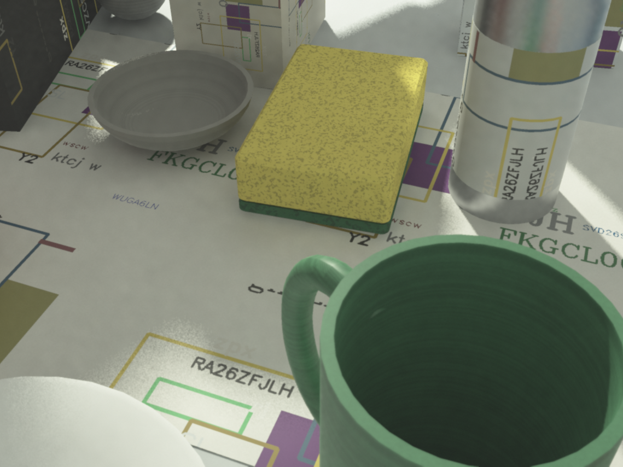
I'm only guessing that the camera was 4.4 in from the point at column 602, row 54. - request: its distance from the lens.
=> approx. 18 in
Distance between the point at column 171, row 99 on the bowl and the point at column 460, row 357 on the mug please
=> approx. 10.9 in
